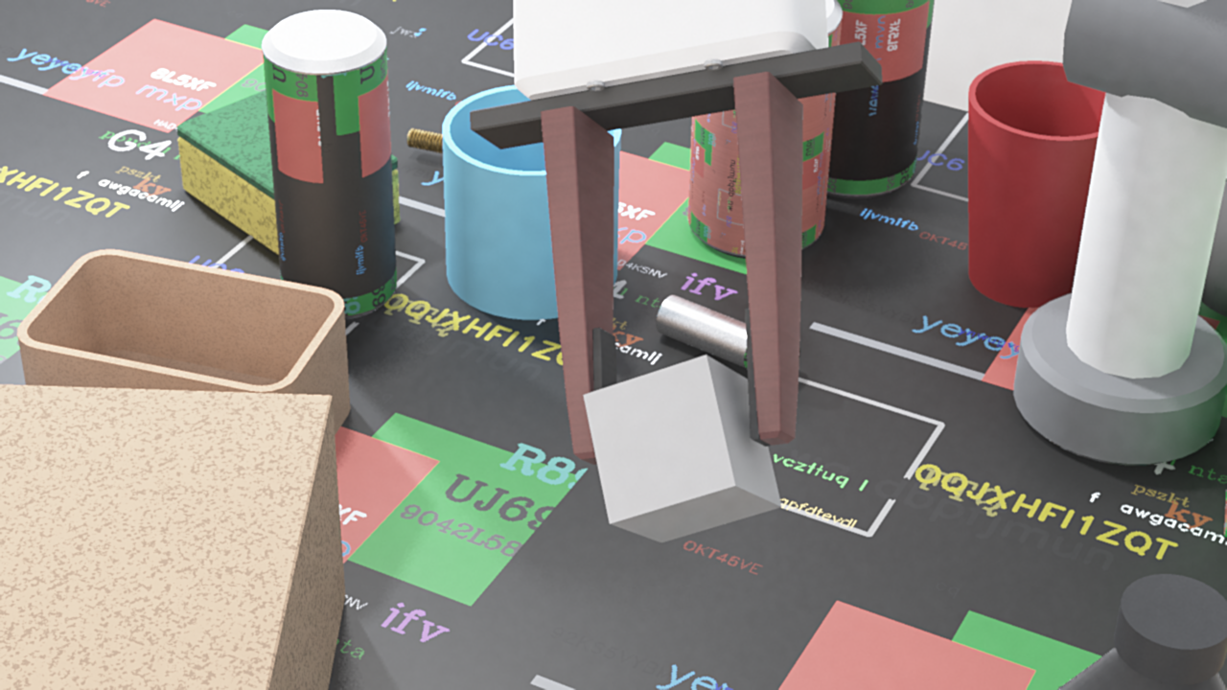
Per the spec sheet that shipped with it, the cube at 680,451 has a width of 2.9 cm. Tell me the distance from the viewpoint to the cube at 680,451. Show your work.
Actual size = 2.9 cm (your figure)
Endpoints: (599, 474), (749, 429)
Apparent size = sqrt((749 - 599)^2 + (474 - 429)^2) = 157 px
Focal length: about 2250 px
Distance = focal length * actual size / apparent size = 2250 * 2.9 / 157 = 41.6 cm
